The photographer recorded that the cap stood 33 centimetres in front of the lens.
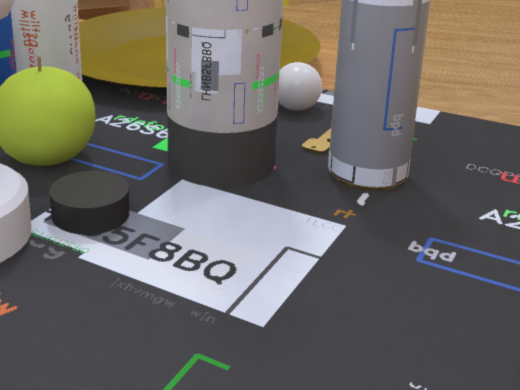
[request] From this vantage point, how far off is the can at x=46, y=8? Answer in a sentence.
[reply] The can at x=46, y=8 has a depth from the camera of 42.4 centimetres.
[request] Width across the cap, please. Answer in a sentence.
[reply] Width-wise, the cap comes in at 3.4 centimetres.
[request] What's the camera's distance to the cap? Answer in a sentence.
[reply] The camera sees the cap at a depth of 33 centimetres.
